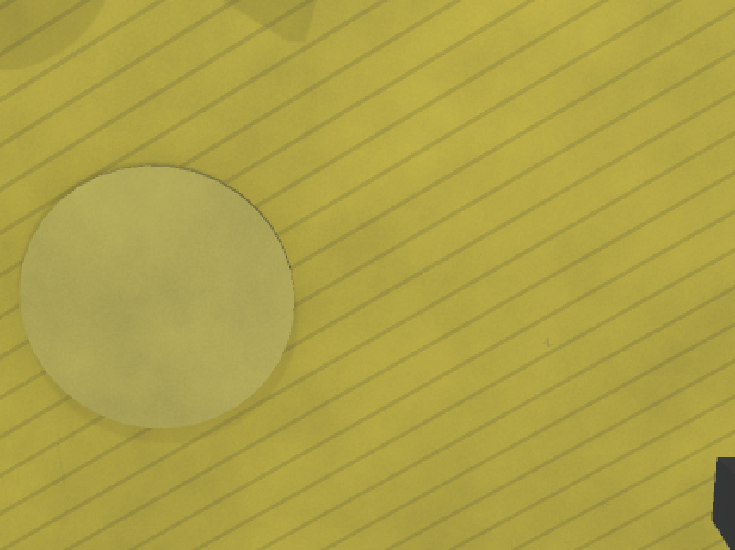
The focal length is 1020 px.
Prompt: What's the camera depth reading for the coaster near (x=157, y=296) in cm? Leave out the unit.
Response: 34.9

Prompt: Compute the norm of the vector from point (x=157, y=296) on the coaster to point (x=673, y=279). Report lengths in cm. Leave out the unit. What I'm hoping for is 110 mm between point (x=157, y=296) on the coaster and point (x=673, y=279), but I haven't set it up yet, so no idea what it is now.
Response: 18

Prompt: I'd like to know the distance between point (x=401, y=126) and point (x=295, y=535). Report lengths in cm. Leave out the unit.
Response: 15.6

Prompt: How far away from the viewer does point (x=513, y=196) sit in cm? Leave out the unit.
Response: 35

